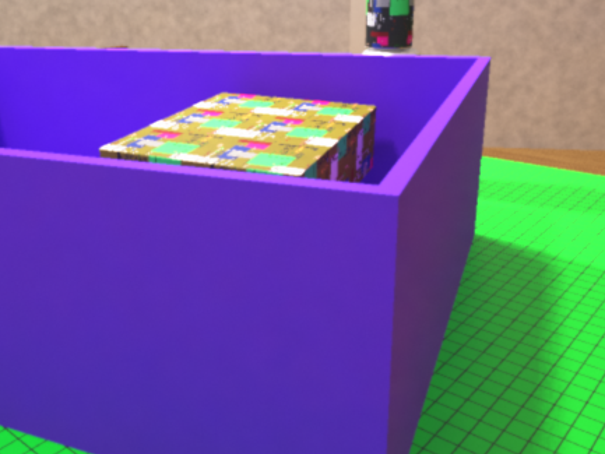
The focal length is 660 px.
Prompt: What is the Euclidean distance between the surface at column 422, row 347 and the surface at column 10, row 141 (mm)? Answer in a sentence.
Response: The surface at column 422, row 347 and the surface at column 10, row 141 are 643 mm apart.

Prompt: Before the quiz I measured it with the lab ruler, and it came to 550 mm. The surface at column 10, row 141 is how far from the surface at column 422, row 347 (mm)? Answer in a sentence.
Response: The segment joining the surface at column 422, row 347 and the surface at column 10, row 141 has a length of 550 mm.

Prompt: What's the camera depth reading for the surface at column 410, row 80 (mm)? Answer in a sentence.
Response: Along the camera's viewing axis, the surface at column 410, row 80 is 533 mm out.

